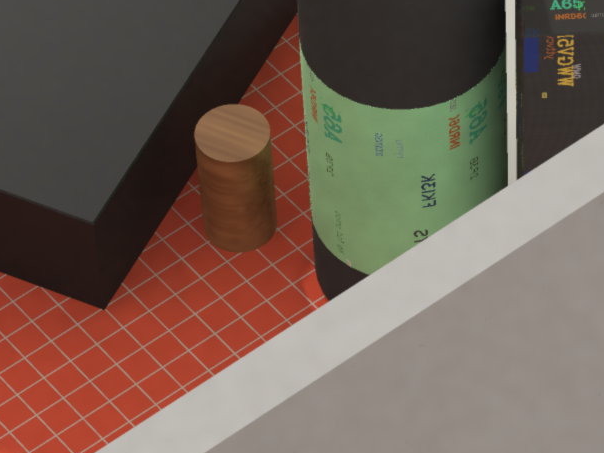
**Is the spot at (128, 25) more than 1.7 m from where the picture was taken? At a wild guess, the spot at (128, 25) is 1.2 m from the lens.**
Yes.

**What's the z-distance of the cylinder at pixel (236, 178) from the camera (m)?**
2

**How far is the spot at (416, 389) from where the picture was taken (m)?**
1.3

